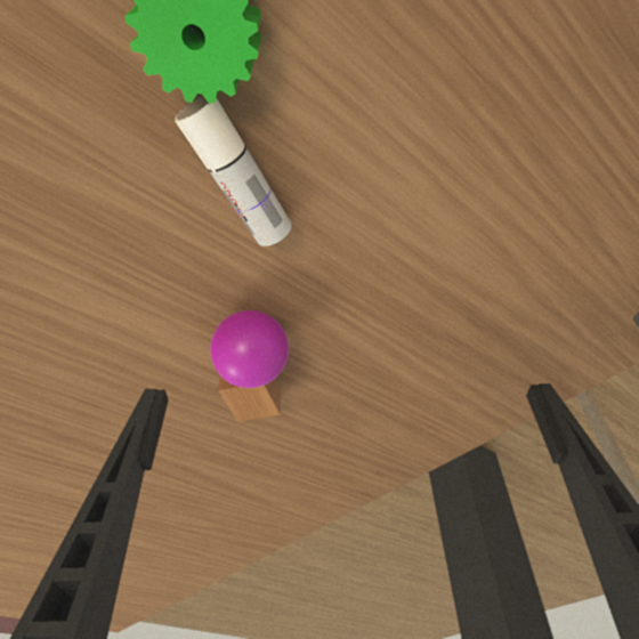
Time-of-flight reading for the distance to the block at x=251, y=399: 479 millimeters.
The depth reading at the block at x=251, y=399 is 479 millimeters.
